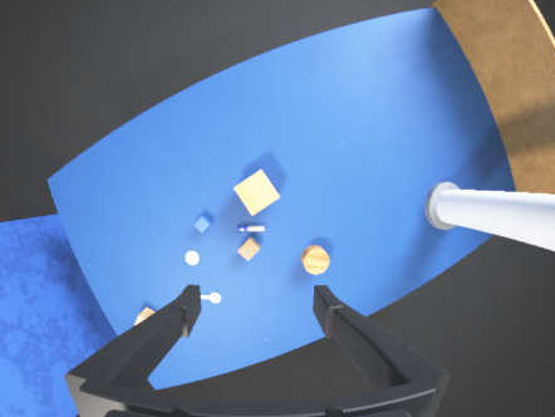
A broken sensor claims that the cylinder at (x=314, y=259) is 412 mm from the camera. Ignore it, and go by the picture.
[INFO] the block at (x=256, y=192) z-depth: 399 mm.
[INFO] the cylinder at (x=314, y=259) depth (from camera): 431 mm.
